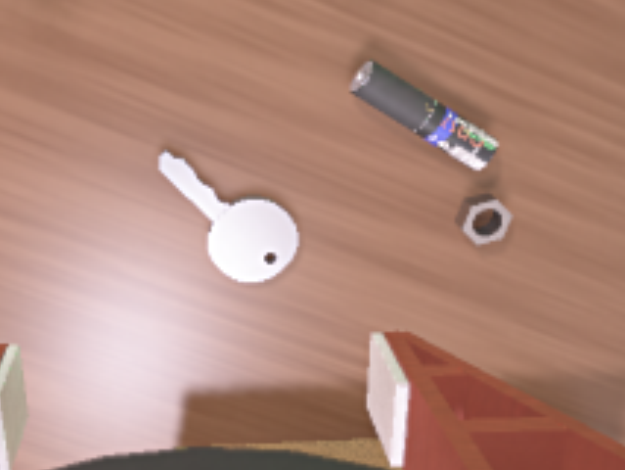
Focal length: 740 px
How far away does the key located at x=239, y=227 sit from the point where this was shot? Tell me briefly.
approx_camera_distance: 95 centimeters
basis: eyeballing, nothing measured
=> The key located at x=239, y=227 sits about 22.3 centimeters away.
